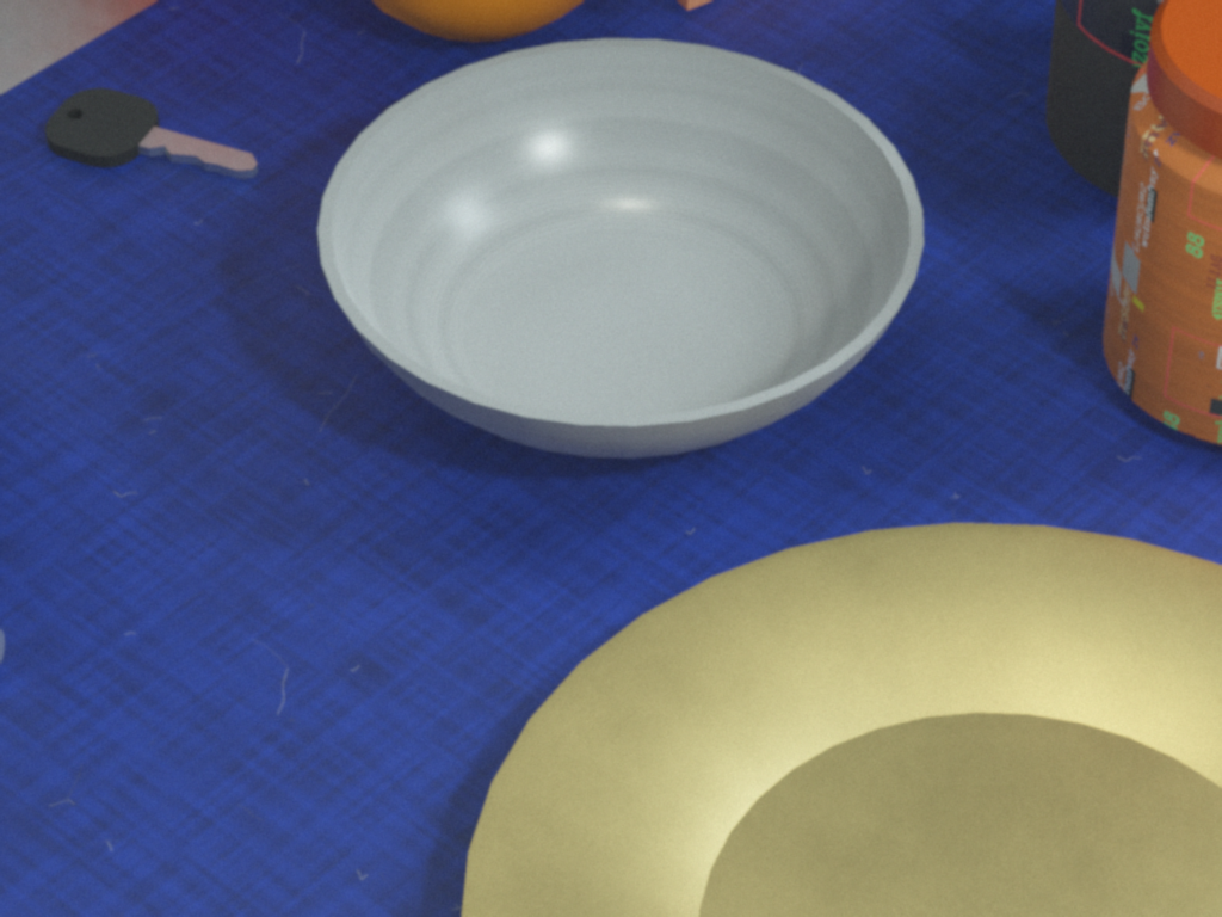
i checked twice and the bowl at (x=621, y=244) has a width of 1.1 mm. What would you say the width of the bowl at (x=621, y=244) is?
Roughly 134 mm. The 1.1 mm figure must have the wrong number or unit.

